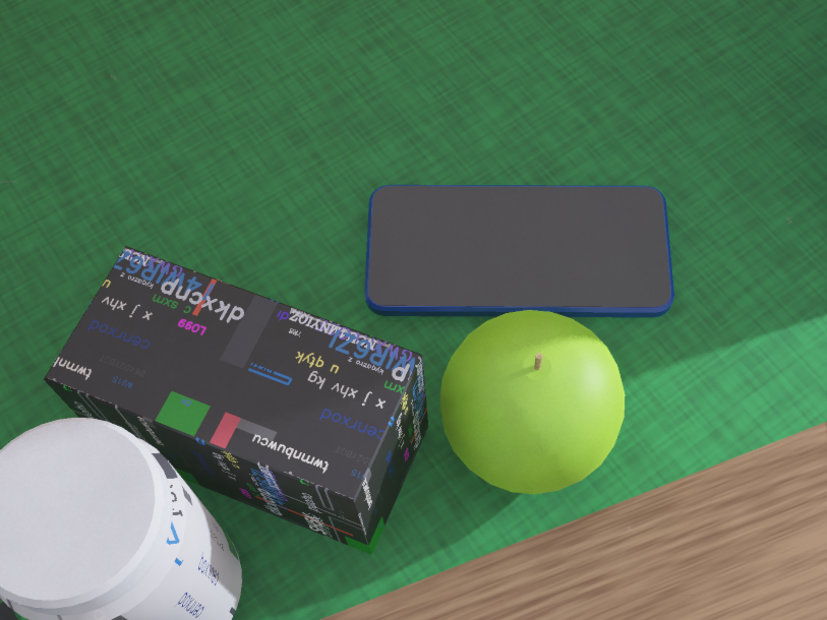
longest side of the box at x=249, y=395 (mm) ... 142
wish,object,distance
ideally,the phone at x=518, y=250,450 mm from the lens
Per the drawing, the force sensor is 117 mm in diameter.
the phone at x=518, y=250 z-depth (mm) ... 478
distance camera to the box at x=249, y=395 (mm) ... 375
